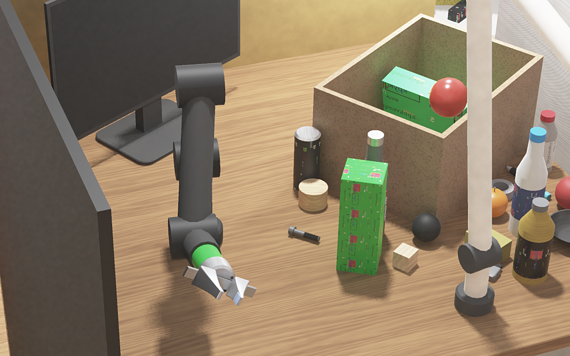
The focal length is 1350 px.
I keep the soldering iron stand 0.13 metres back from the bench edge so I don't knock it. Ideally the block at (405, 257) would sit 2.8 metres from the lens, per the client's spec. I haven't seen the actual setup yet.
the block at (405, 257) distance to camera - 2.54 metres
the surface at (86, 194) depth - 1.92 metres
